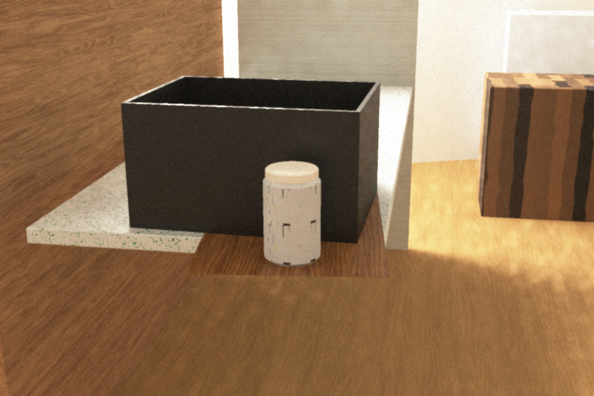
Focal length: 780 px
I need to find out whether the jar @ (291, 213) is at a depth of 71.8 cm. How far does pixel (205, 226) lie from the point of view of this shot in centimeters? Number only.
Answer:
133
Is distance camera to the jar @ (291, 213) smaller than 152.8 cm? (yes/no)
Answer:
yes
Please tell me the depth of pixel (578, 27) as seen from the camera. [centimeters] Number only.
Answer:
378.1
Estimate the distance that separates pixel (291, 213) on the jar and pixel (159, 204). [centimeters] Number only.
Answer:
29
